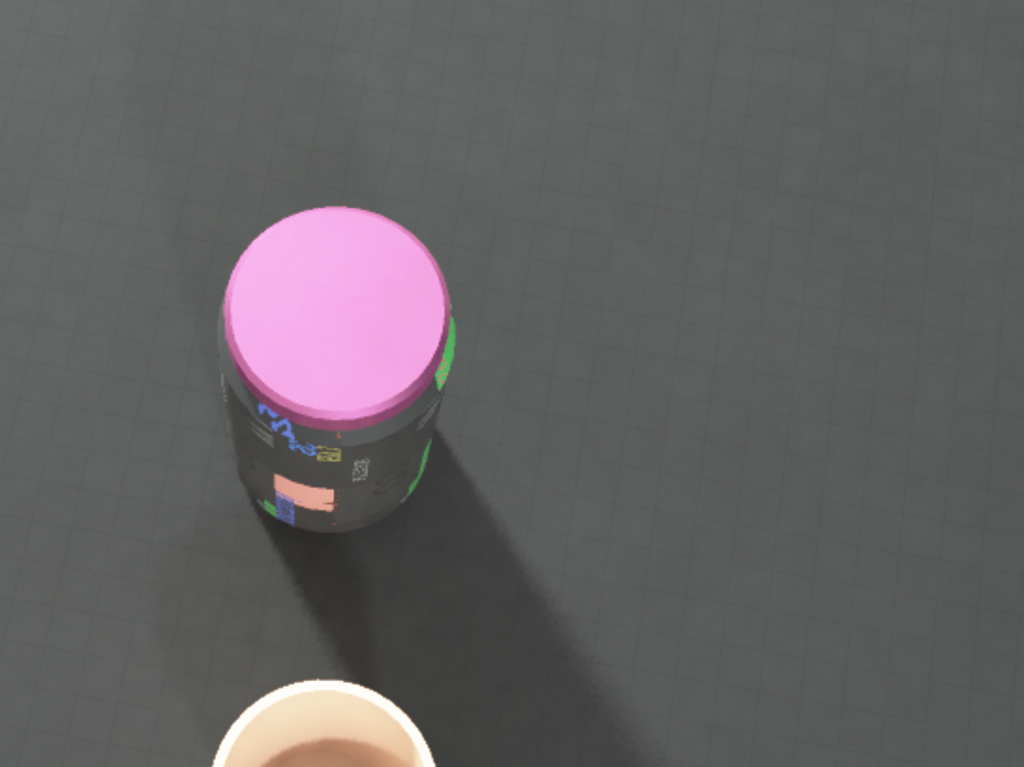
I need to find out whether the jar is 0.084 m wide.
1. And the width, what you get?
Measured across, the jar comes to 0.068 m.
